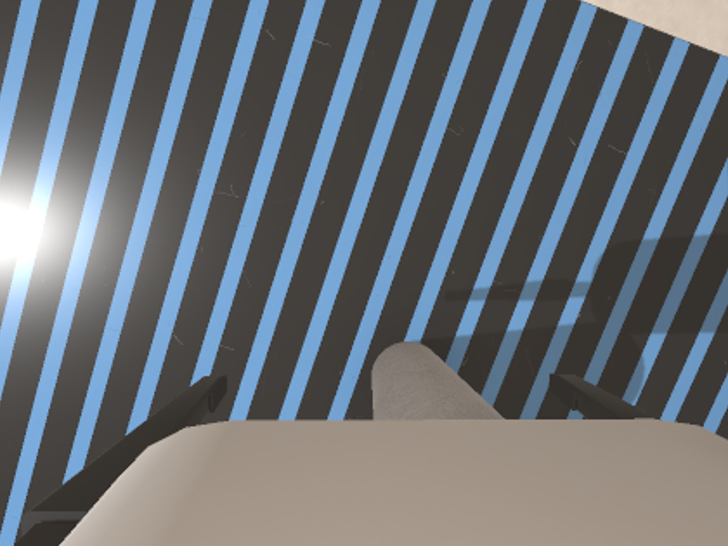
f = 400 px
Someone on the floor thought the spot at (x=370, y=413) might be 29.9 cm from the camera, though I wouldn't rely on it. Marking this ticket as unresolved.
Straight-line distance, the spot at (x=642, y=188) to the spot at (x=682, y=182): 2.5 cm.
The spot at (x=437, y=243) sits 24.8 cm from the camera.
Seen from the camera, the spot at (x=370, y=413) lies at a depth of 26.3 cm.
